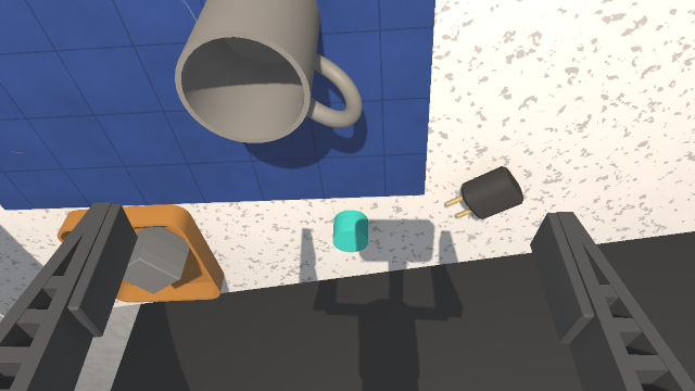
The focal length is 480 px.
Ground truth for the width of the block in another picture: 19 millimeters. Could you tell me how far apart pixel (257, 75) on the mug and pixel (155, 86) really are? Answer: I'd say 83 millimeters.
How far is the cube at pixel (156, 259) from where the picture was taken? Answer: It's roughly 428 millimeters from the lens.
